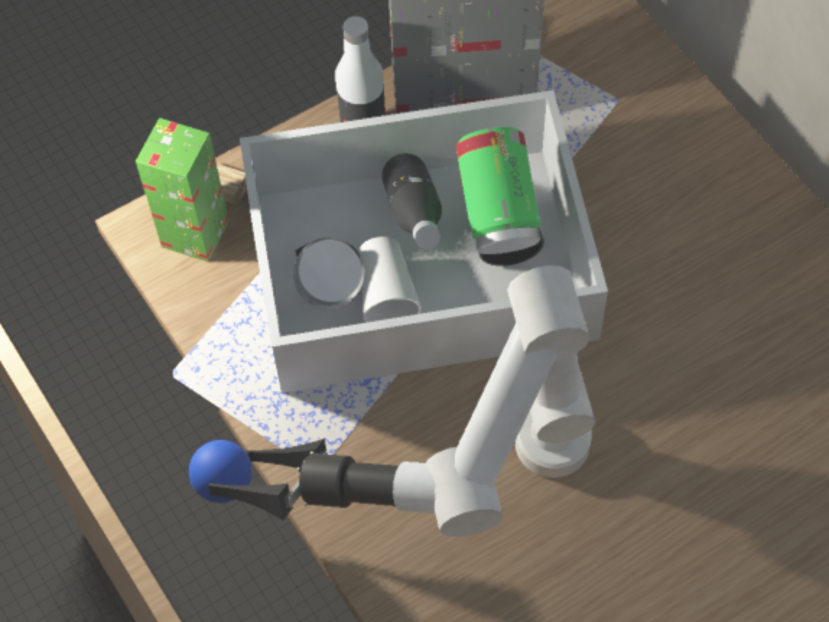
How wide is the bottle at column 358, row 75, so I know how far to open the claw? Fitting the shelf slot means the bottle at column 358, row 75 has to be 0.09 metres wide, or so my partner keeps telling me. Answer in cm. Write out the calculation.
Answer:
Distance ≈ 204.5 cm
Edge pixels: (336, 70), (381, 66)
Size in pixels = √((381 − 336)² + (70 − 66)²) = 45 px
Focal length ≈ 1640 px
Real size = distance × size in pixels / focal length = 204.5 × 45 / 1640 = 5.6 cm
